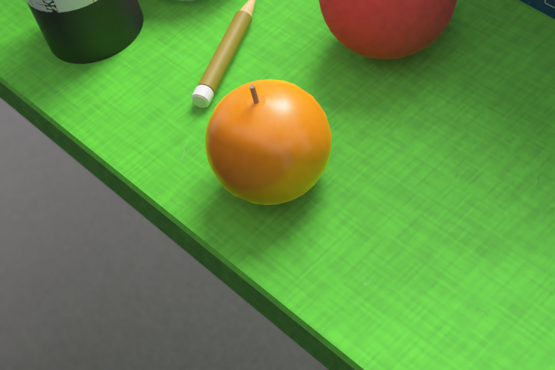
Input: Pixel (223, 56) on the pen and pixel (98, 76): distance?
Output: 78 mm.
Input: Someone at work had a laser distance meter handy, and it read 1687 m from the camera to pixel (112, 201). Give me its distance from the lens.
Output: That 1687 m doesn't fit this picture. I'd estimate 1687 mm.
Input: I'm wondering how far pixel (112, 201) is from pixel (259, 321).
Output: 383 mm.
